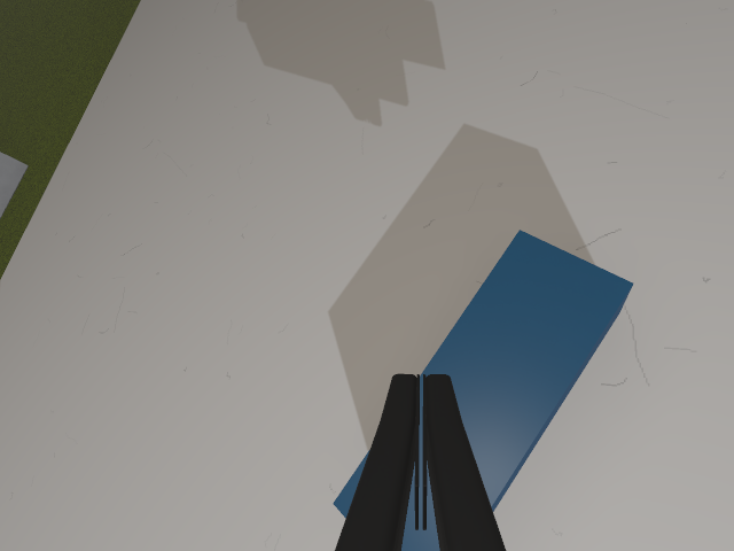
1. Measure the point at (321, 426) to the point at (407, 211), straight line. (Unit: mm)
139 mm
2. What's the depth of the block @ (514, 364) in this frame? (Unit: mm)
146 mm
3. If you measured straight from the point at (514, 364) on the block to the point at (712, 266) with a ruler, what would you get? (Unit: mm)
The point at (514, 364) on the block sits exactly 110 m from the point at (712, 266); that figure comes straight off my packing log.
Roughly 110 mm. The 110 m figure must have the wrong number or unit.
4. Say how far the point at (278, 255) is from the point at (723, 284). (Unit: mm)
258 mm
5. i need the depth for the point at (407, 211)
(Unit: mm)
248 mm
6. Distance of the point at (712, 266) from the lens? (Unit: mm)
160 mm
